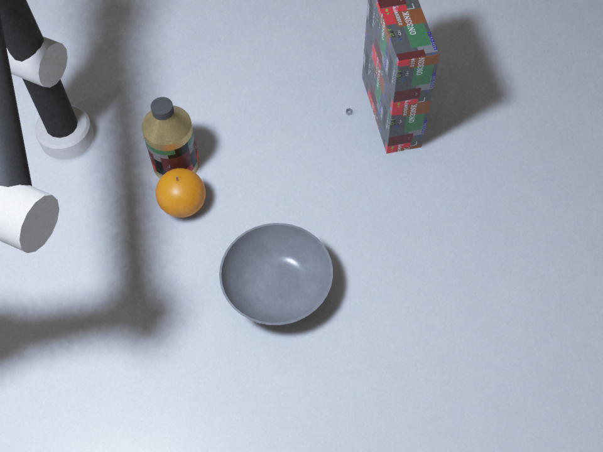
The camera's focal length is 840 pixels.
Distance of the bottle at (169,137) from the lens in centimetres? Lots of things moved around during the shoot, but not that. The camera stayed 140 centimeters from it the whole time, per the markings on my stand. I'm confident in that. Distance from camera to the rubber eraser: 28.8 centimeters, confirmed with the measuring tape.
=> 140 centimeters.
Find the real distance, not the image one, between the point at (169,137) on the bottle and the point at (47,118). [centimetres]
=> 23.3 centimeters.
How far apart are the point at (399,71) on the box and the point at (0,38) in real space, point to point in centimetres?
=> 60.3 centimeters.
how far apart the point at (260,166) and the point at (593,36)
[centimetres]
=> 72.1 centimeters.
